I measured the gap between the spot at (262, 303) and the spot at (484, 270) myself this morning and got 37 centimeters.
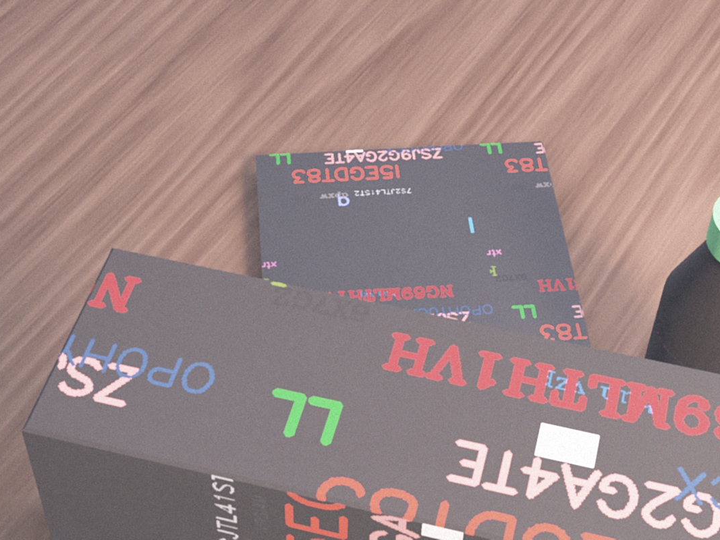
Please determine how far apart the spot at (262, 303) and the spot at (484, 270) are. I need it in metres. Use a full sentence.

Measured in 3D, the distance from the spot at (262, 303) to the spot at (484, 270) is 0.37 m.

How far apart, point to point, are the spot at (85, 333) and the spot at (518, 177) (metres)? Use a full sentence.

In the real scene, the spot at (85, 333) and the spot at (518, 177) are separated by 0.433 m, point to point.

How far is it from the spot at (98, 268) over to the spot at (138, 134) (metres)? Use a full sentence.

Measured point to point, the spot at (98, 268) and the spot at (138, 134) are 0.091 m apart.

